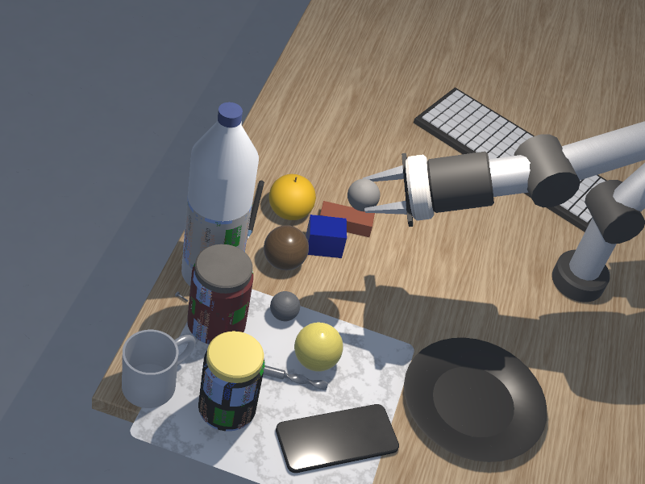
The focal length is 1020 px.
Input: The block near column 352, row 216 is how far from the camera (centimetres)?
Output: Estimated at 158 centimetres.
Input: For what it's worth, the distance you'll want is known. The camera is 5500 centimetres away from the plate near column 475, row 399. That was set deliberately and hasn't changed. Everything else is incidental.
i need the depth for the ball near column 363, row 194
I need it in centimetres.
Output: About 131 centimetres from the camera.
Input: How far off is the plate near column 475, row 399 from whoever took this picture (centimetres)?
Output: 5500 centimetres can't be right. It looks like about 141 centimetres.
